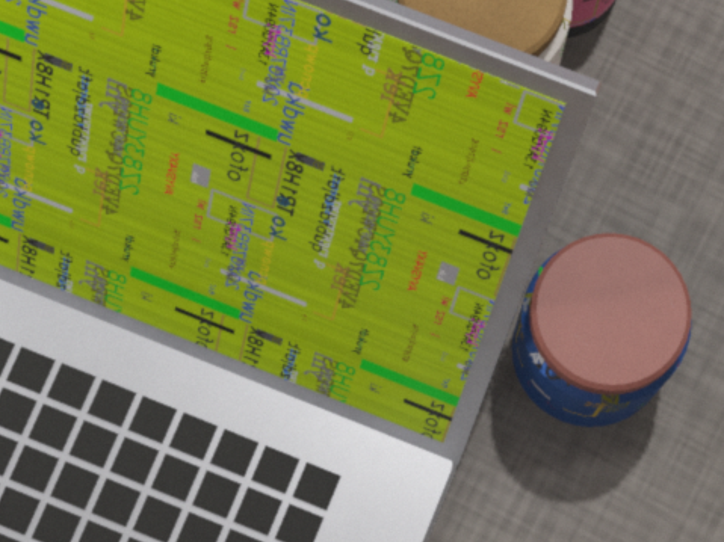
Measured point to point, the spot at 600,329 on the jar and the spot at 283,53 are 16.4 centimetres apart.
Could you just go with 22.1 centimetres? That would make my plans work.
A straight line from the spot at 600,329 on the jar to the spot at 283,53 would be 16.4 centimetres long.
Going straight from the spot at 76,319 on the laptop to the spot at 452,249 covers 19 centimetres.
